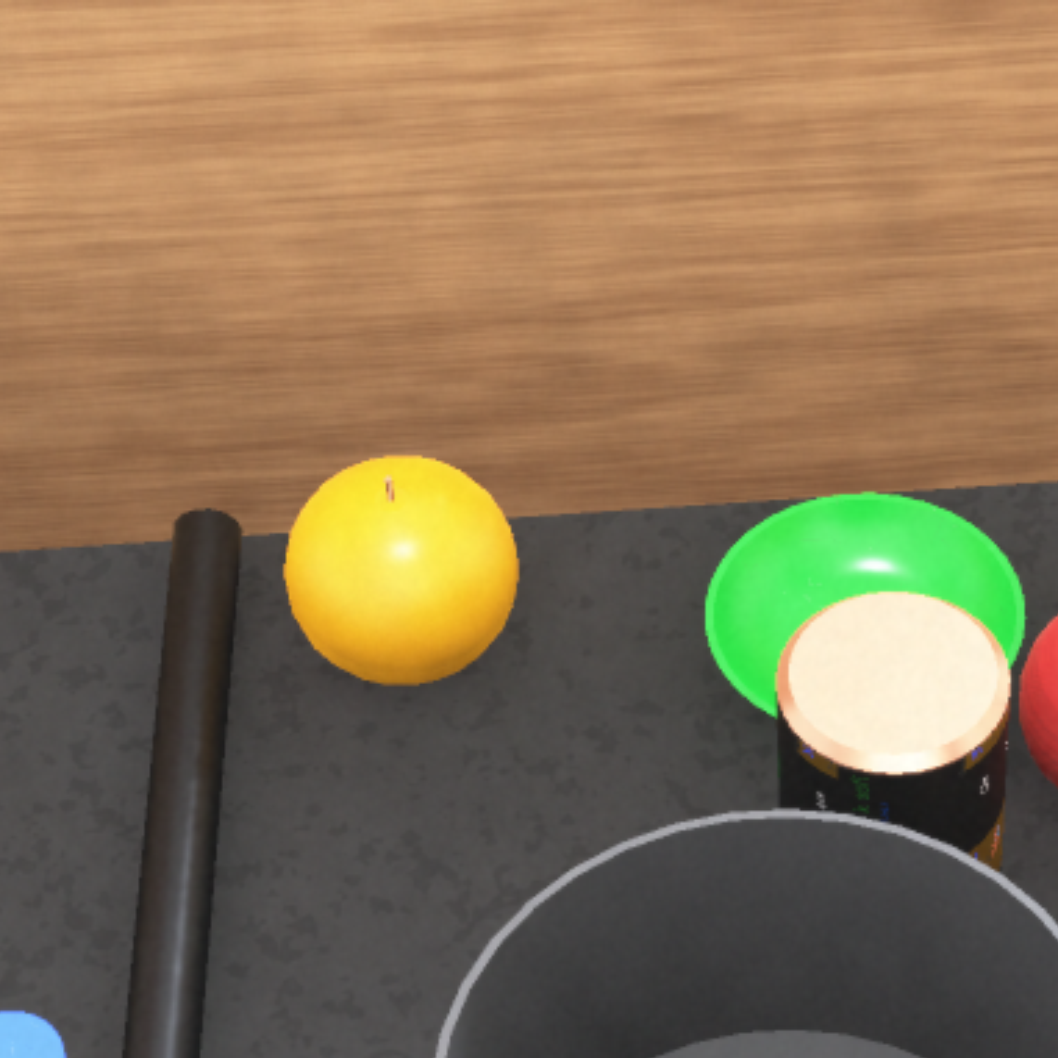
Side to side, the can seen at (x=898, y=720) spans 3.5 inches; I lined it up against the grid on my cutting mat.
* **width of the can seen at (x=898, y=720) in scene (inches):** 3.5
